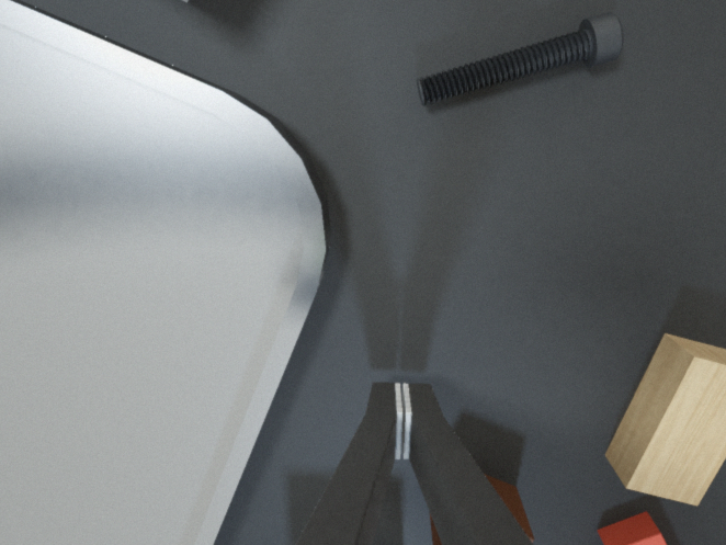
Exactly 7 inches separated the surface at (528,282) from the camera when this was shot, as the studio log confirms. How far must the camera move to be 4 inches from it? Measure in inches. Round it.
That comes to 3 inches.

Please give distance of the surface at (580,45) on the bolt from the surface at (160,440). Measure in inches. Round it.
8 inches

